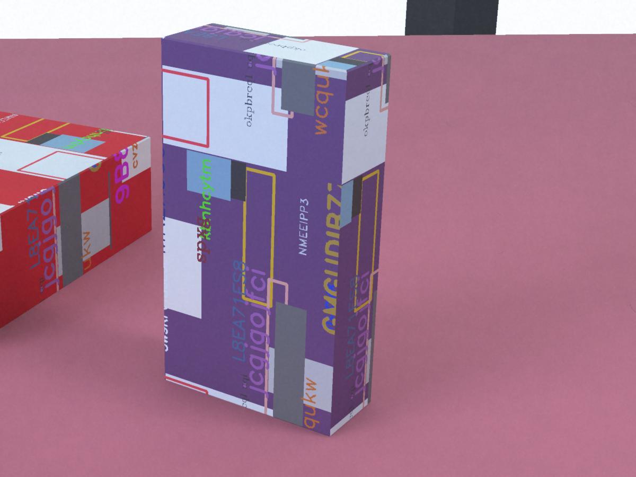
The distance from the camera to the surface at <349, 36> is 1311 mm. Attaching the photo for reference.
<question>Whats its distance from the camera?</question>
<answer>1311 mm</answer>
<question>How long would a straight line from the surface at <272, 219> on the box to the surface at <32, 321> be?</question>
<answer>around 185 mm</answer>
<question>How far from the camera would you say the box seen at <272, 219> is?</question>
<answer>around 538 mm</answer>
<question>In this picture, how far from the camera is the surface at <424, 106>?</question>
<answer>around 1071 mm</answer>
